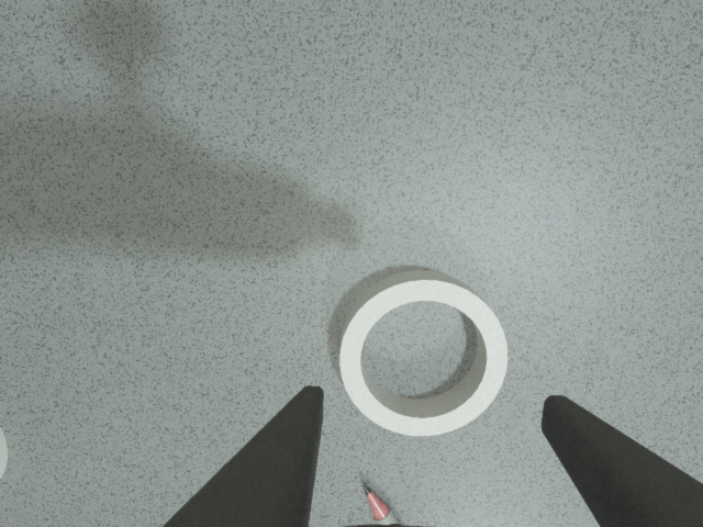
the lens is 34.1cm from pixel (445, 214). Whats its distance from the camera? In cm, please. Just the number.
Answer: 34.1
